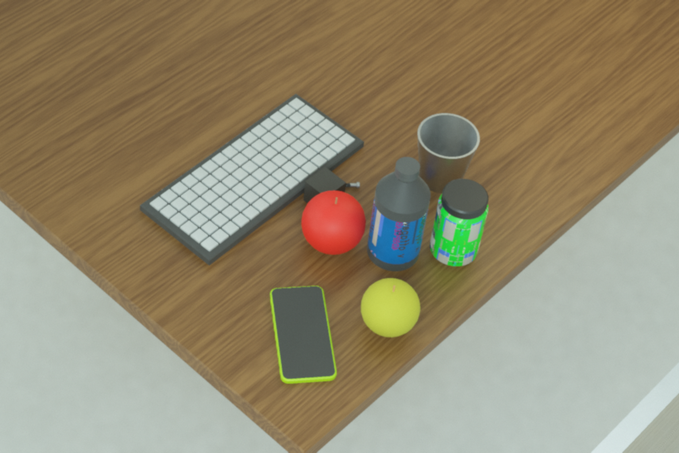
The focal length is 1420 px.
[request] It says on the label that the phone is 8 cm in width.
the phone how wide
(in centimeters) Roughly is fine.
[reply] 8 cm
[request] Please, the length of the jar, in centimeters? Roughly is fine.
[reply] 14 cm
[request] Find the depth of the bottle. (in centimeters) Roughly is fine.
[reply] 204 cm
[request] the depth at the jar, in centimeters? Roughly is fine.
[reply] 206 cm
